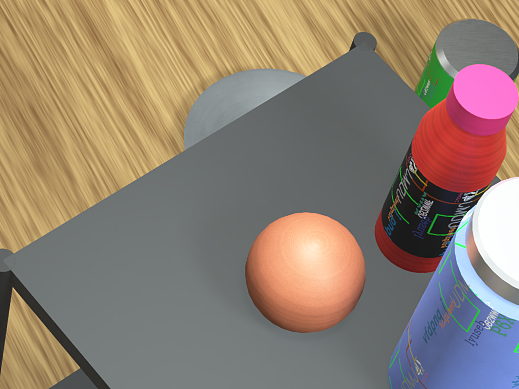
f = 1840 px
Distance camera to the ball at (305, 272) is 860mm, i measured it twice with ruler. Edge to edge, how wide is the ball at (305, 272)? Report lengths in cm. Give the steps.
Depth ≈ 86.0 cm (your figure)
Edge pixels: (263, 230), (348, 315)
Apparent size = sqrt((348 - 263)^2 + (315 - 230)^2) = 120 px
Actual size = depth * apparent size / focal length = 86.0 * 120 / 1840 = 5.6 cm
